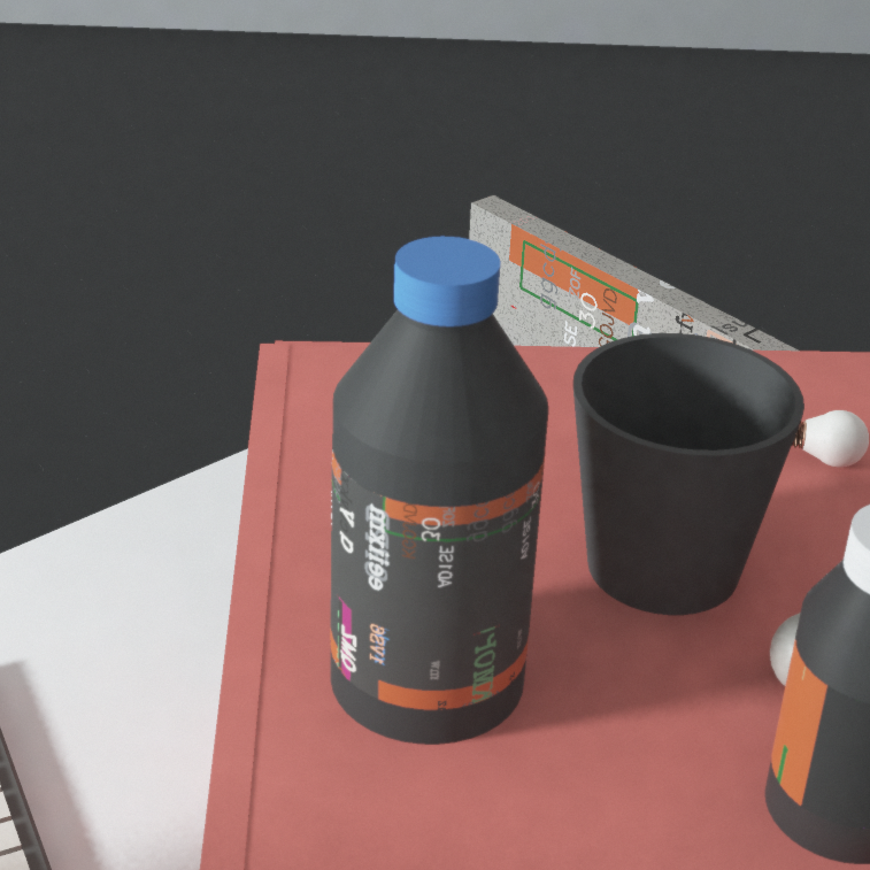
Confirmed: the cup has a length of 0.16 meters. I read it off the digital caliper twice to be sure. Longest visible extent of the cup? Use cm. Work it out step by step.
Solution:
Real span = 16.0 cm (as stated)
There's nothing to calculate: the length is 16.0 cm.
